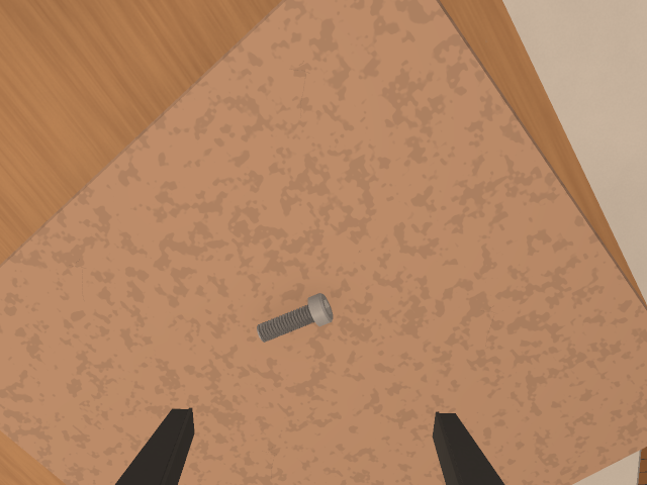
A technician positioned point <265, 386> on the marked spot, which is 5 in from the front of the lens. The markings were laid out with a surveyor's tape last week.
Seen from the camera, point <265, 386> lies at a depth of 5 in.
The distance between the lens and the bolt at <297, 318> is 4 in.
